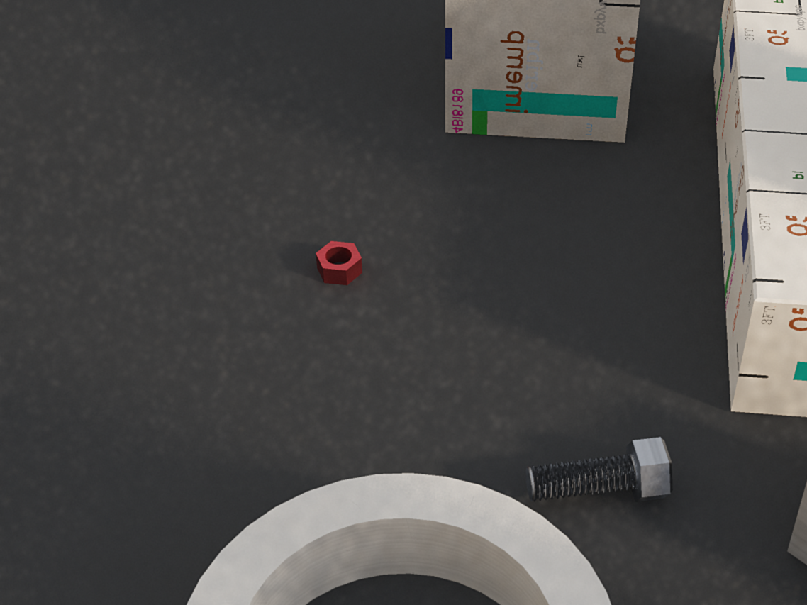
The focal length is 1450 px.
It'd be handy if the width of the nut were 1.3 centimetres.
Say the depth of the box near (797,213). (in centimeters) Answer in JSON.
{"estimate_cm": 41.4}
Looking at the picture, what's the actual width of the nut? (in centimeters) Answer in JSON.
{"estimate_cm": 1.4}
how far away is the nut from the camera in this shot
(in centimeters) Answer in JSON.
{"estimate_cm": 46.5}
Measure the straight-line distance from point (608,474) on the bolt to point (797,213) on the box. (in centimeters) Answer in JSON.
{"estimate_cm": 9.5}
